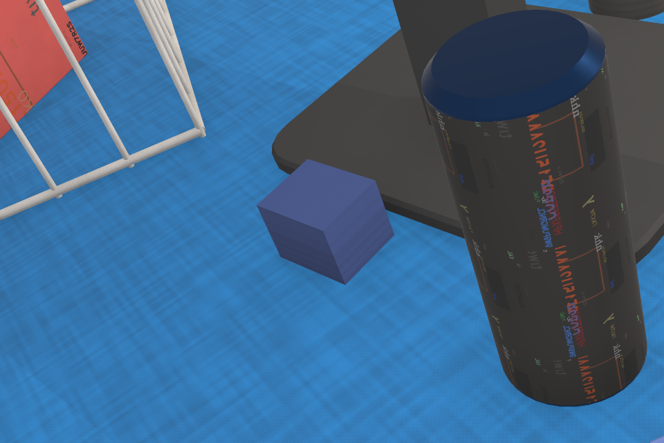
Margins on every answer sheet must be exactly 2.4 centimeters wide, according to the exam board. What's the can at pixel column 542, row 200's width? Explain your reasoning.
Distance ≈ 28.8 cm
Endpoints: (460, 221), (626, 197)
Size in pixels = √((626 - 460)² + (221 - 197)²) = 168 px
Focal length ≈ 930 px
Actual size = distance × size in pixels / focal length = 28.8 × 168 / 930 = 5.2 cm
